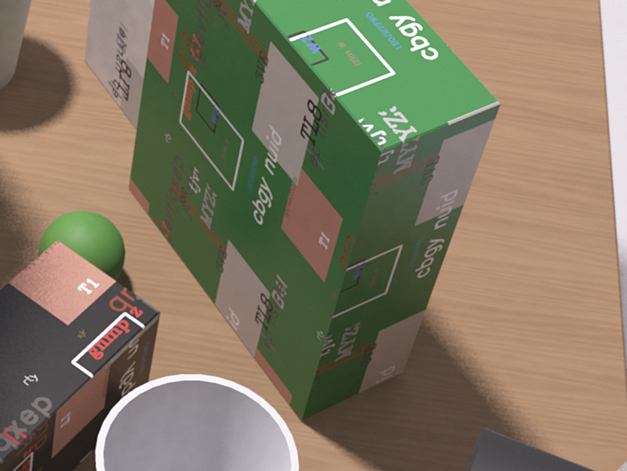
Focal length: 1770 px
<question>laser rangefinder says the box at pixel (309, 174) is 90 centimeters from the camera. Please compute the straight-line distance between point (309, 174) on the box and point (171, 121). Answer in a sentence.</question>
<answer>I get 14 centimeters.</answer>
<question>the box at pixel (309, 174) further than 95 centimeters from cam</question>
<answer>no</answer>
